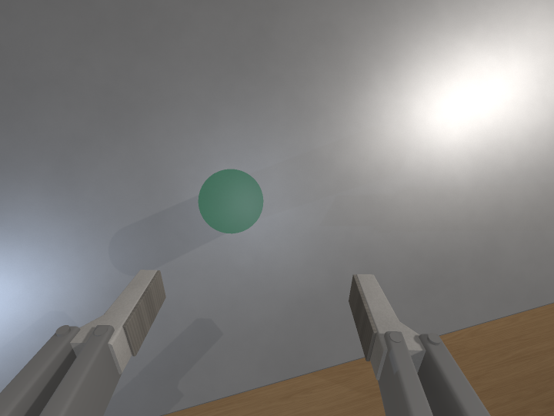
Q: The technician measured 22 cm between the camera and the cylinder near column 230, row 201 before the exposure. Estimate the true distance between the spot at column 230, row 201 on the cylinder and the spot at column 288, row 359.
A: 21.5 cm
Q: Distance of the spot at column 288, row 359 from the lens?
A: 32.3 cm
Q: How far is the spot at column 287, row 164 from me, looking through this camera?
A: 32.1 cm
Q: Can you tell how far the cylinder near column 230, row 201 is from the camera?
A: 22 cm
